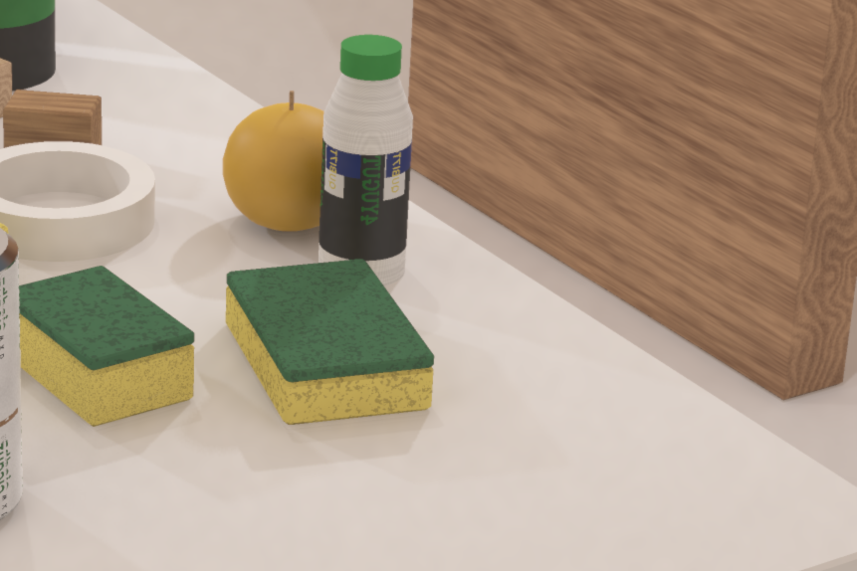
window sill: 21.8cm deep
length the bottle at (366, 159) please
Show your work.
Depth ≈ 131.9 cm
Edges: (361, 259), (372, 35)
Size in the image = √((372 - 361)² + (259 - 35)²) = 224 px
Focal length ≈ 2660 px
Physical size = depth × size in the image / focal length = 131.9 × 224 / 2660 = 11.1 cm
